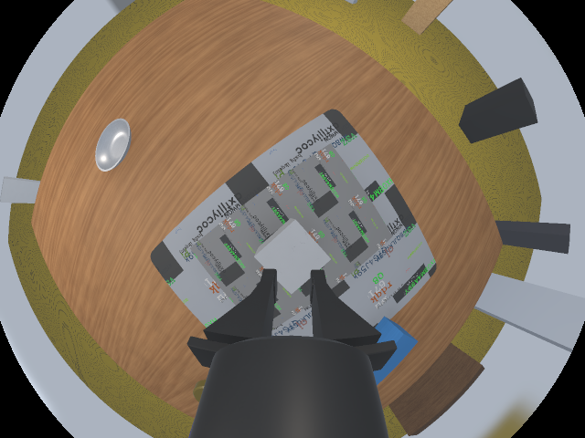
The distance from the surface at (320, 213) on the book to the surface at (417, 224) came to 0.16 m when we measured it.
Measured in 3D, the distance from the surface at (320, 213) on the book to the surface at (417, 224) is 0.16 m.
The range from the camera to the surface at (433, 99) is 1.183 m.
